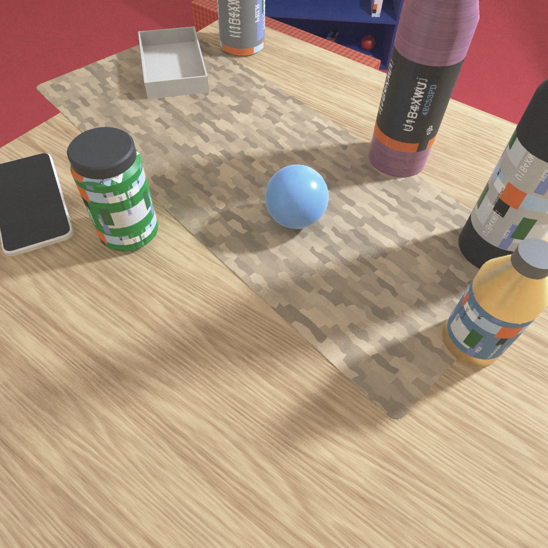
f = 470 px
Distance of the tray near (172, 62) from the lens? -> 29 in
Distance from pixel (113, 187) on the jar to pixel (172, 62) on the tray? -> 15.4 in
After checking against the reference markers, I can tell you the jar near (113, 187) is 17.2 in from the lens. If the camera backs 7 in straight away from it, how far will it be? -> 24.2 in
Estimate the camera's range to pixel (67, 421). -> 16 in
